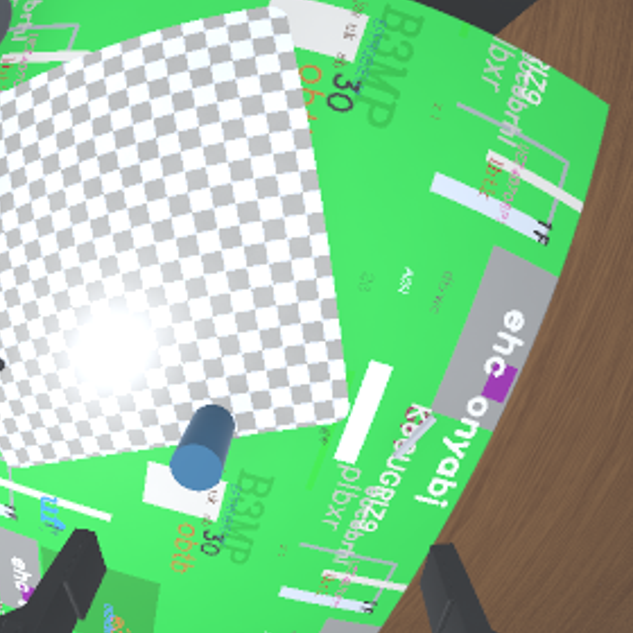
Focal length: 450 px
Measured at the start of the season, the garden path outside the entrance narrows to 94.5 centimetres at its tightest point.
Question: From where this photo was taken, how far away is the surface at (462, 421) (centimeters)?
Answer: 27.7 centimetres.

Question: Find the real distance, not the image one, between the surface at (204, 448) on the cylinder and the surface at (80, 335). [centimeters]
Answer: 11.5 centimetres.

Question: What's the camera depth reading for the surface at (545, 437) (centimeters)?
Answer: 107.1 centimetres.

